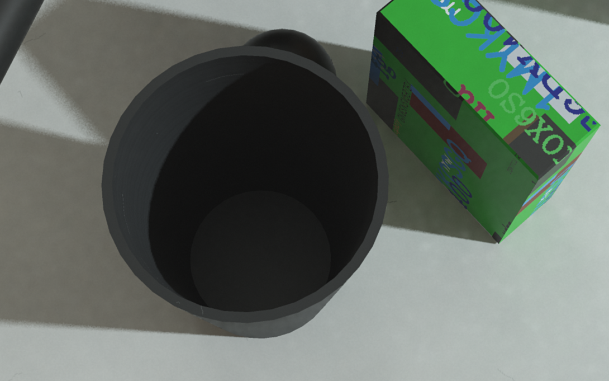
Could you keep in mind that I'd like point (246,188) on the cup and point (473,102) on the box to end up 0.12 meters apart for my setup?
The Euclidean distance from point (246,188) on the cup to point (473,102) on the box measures 0.11 meters.
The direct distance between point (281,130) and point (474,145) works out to 0.06 meters.
